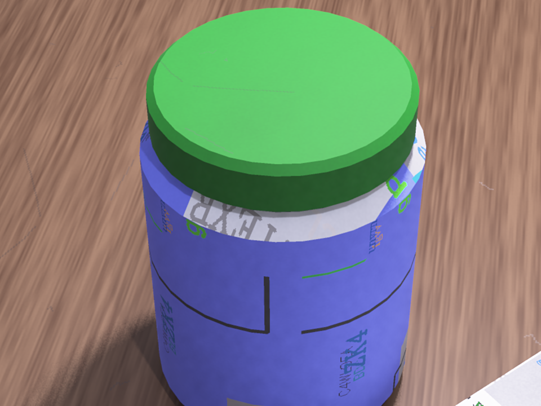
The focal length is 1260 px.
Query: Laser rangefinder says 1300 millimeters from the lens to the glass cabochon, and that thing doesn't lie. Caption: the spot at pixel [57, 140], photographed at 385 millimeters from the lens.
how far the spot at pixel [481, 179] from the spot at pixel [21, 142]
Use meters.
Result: 0.139
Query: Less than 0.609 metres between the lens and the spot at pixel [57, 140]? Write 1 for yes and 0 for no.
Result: 1
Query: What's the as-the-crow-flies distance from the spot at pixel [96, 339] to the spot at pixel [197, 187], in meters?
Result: 0.088
